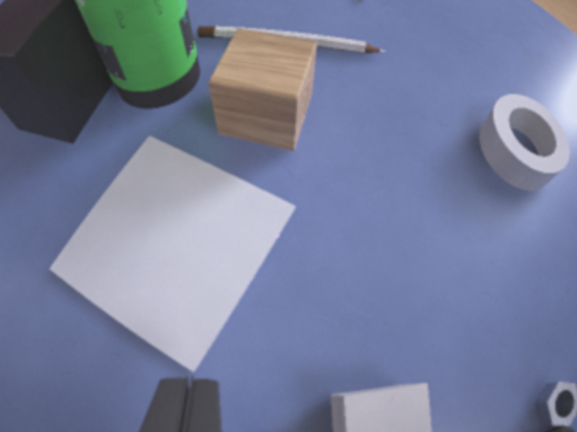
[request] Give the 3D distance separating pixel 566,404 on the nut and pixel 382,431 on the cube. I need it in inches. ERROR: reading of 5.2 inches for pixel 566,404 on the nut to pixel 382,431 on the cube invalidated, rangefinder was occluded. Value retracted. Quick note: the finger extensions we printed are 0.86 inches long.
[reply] Roughly 4.1 inches.
